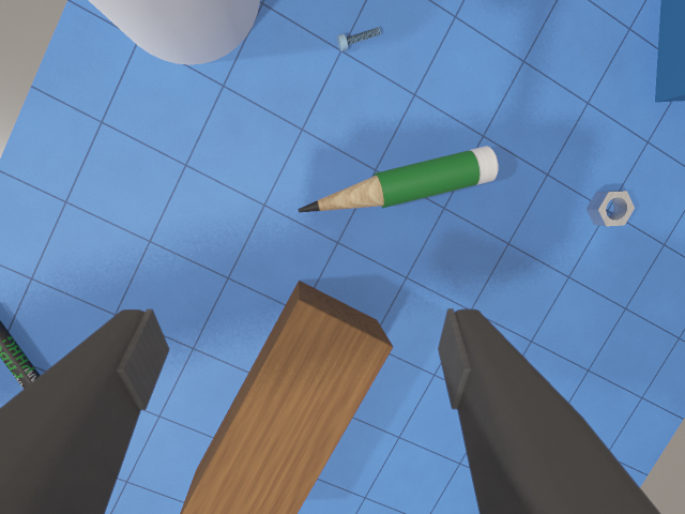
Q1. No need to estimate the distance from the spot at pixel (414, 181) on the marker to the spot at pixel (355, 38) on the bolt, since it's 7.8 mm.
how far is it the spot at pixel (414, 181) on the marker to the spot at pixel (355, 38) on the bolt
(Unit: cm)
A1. I think there's been a mix-up: it looks like 7.8 centimeters, not 7.8 mm.

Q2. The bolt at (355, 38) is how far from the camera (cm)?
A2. around 20.5 centimeters

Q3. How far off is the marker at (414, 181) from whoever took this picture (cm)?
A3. around 20.6 centimeters

